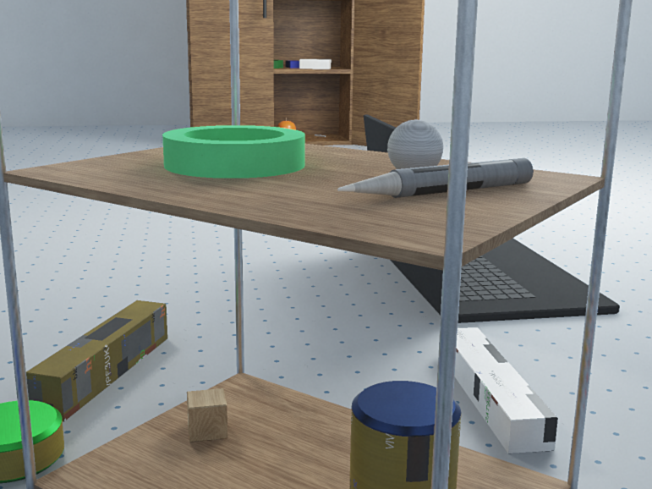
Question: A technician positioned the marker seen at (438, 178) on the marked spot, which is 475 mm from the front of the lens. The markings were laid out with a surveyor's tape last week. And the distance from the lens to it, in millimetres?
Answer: 475 mm

